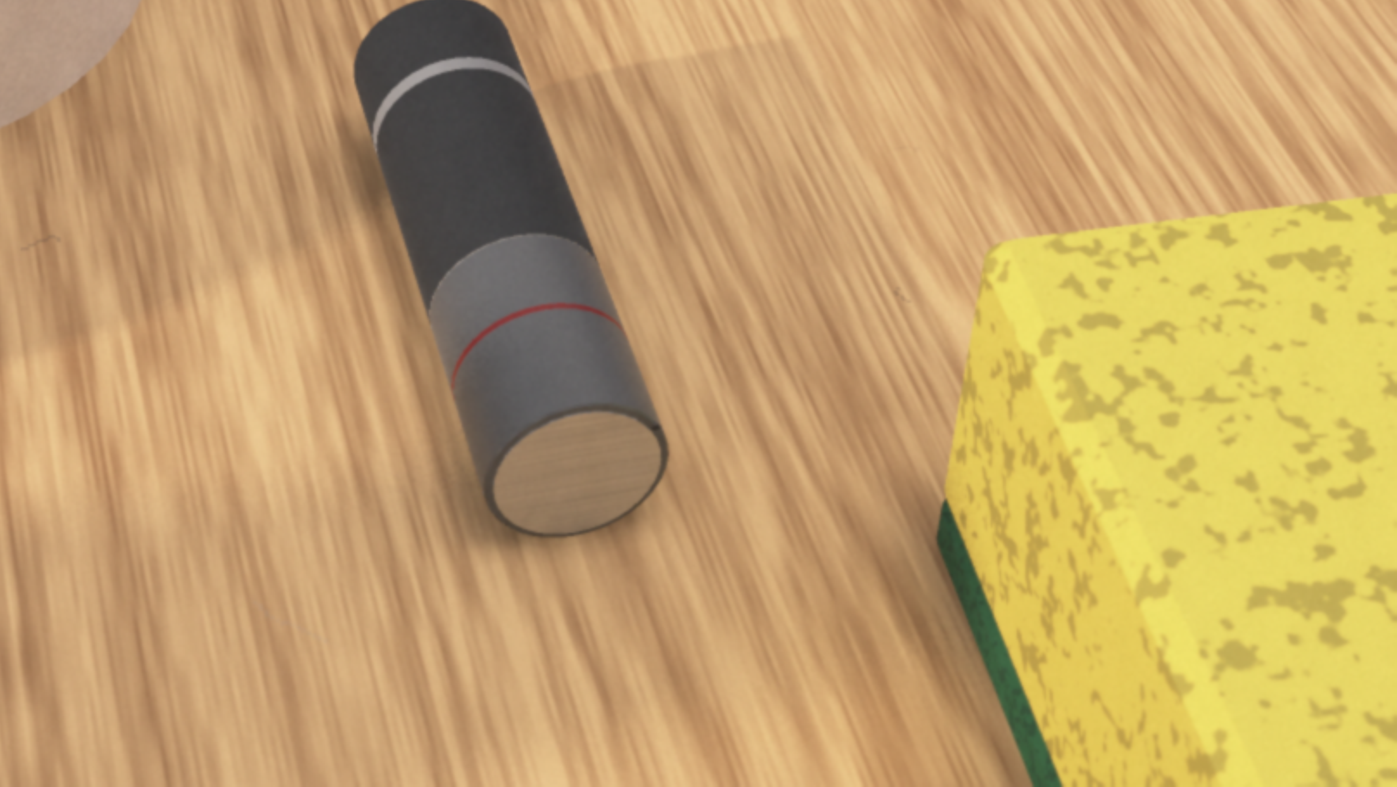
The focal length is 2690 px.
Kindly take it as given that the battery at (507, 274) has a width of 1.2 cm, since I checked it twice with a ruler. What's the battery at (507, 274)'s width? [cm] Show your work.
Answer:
Physical size = 1.2 cm (as stated)
So the width is 1.2 cm.
